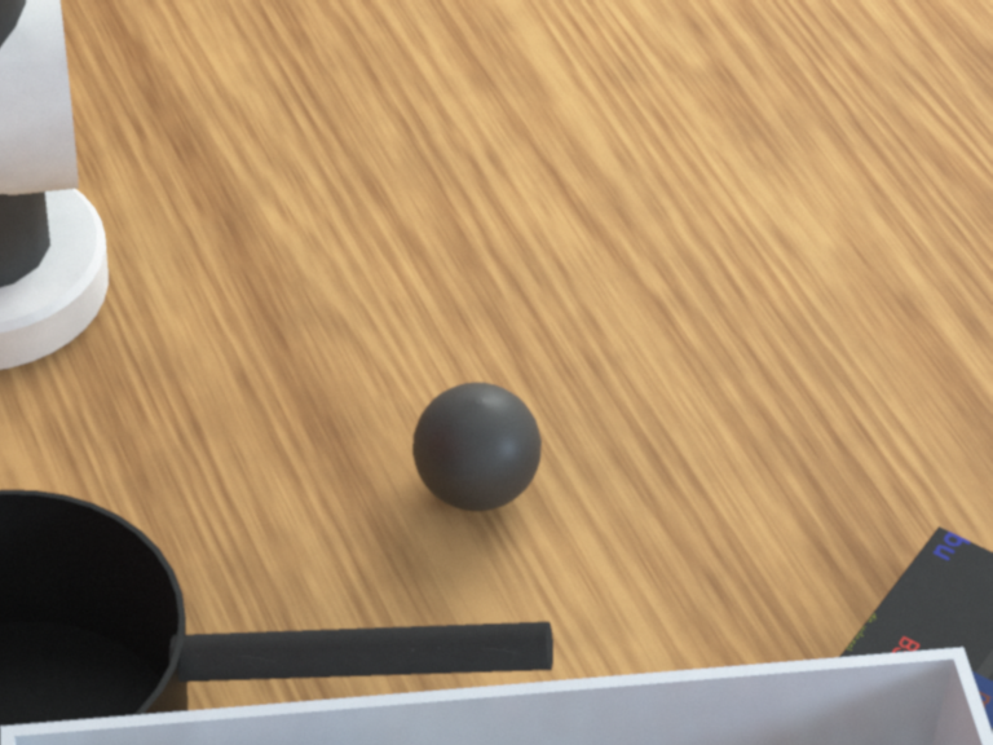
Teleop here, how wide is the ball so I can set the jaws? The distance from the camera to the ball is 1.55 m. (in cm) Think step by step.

Depth = 155.0 cm (as stated)
Endpoints: (418, 423), (536, 470)
Size in the image = √((536 − 418)² + (470 − 423)²) = 127 px
Focal length ≈ 2720 px
Actual size = depth × size in the image ÷ focal length = 155.0 × 127 ÷ 2720 = 7.2 cm
